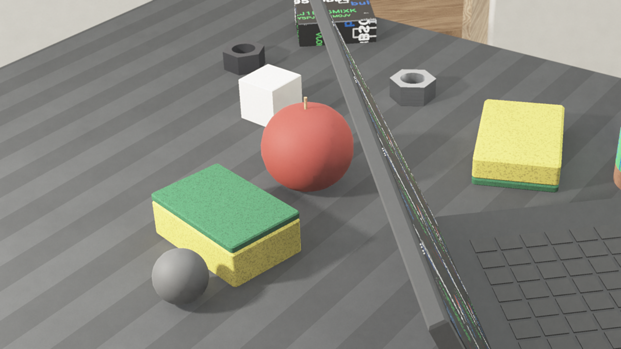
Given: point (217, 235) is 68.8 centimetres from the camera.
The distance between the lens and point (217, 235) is 68.8 centimetres.
